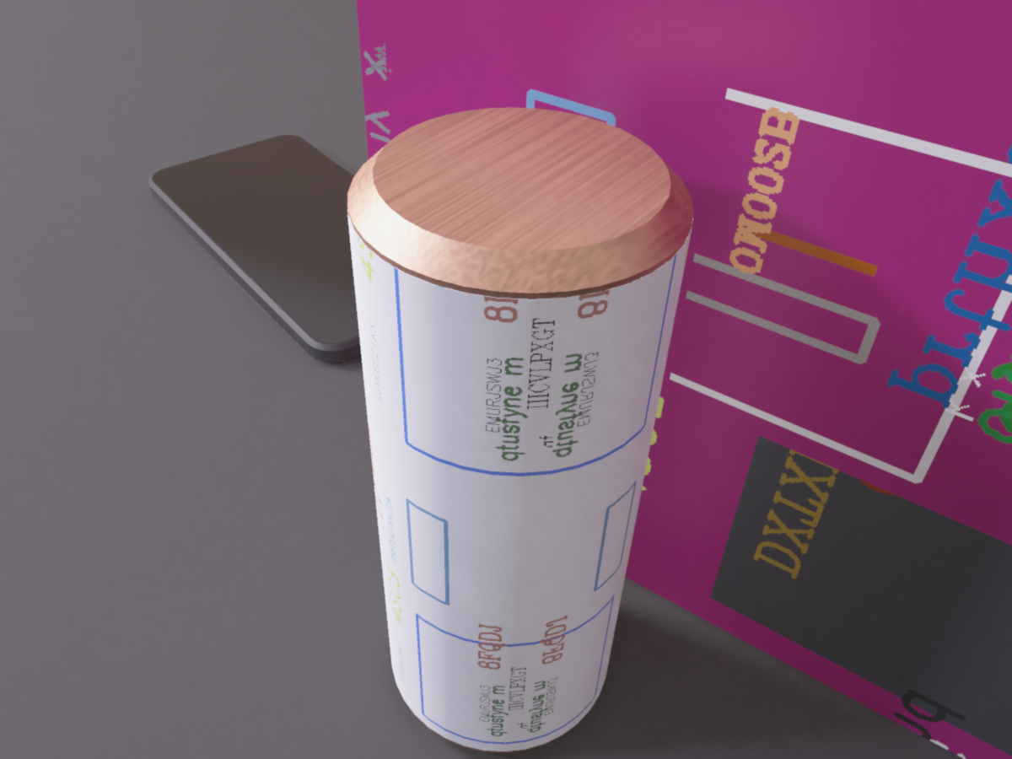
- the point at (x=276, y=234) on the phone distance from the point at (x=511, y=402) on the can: 24.9cm
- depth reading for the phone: 35.3cm
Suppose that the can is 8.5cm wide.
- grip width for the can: 8.5cm
